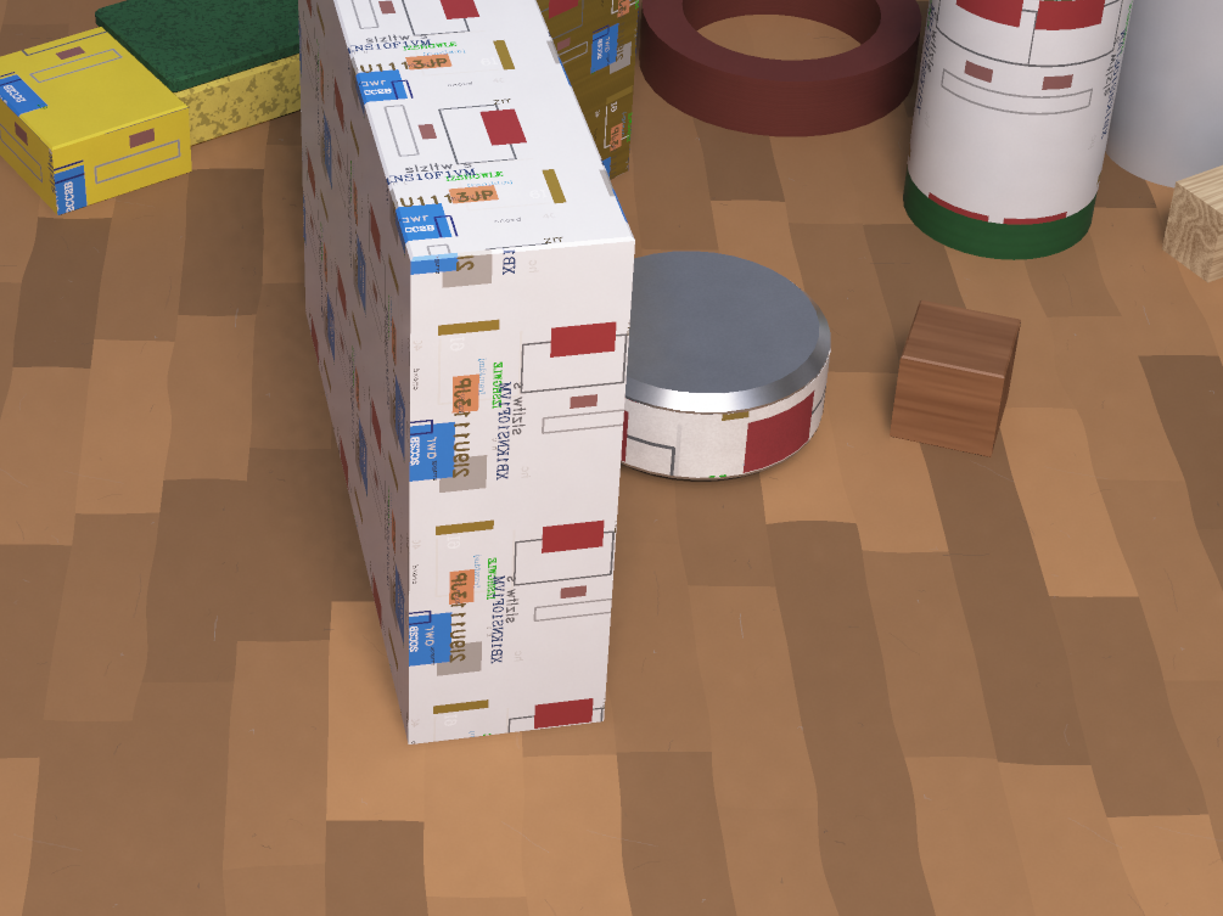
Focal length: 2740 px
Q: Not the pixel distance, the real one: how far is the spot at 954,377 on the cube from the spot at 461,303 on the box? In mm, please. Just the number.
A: 240
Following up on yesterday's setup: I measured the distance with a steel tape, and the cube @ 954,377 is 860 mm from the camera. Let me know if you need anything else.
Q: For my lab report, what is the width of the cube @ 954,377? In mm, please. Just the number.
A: 34
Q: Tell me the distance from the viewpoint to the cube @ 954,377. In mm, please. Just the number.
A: 860
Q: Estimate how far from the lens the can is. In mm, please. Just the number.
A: 852
